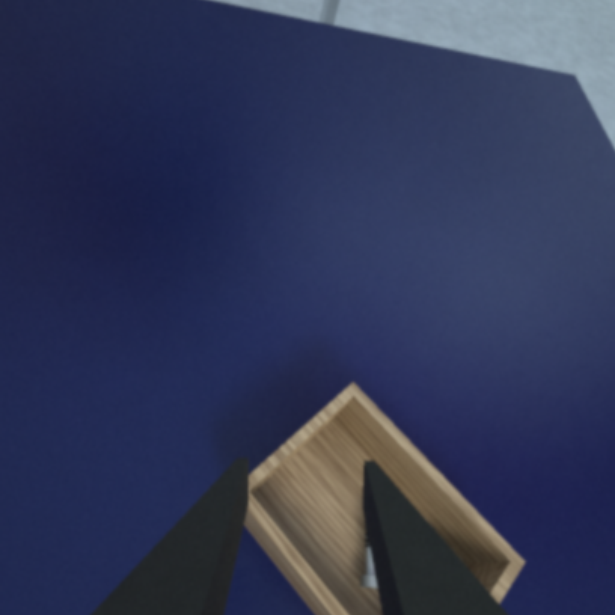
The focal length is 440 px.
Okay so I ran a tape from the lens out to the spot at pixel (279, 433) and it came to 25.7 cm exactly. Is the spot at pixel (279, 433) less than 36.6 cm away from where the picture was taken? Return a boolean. True
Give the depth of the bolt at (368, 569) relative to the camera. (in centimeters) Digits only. 22
